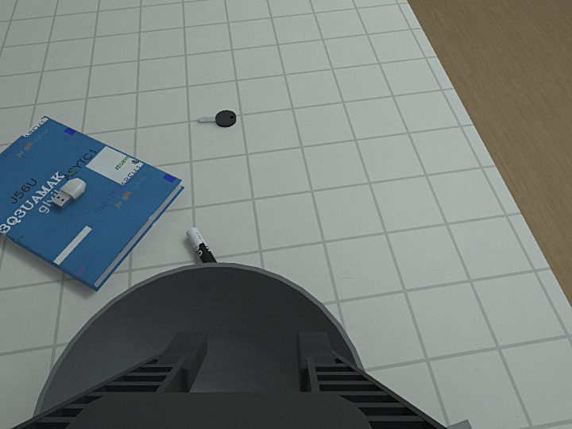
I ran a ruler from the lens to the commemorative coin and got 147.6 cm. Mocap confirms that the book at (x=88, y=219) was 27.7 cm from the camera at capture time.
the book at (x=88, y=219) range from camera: 27.7 cm.
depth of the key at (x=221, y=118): 33.2 cm.
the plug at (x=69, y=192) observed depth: 28 cm.
